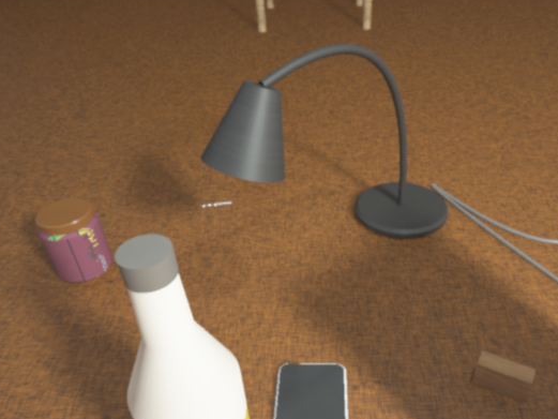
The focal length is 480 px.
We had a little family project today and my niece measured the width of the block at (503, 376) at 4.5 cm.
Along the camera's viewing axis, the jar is 78.1 cm out.
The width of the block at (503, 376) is 4.5 cm.
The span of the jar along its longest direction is 14.4 cm.
